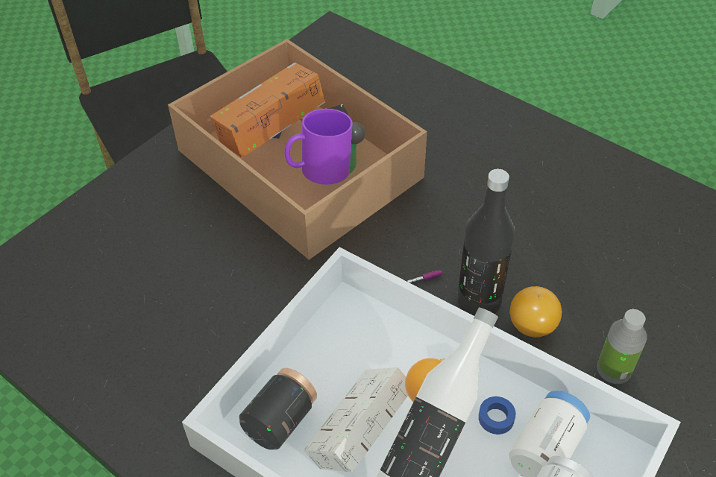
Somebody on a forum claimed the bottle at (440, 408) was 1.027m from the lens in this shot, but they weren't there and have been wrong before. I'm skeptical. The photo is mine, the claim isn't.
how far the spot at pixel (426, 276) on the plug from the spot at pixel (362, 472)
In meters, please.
I'd say 0.38m.
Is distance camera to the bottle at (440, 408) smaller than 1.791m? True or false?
True
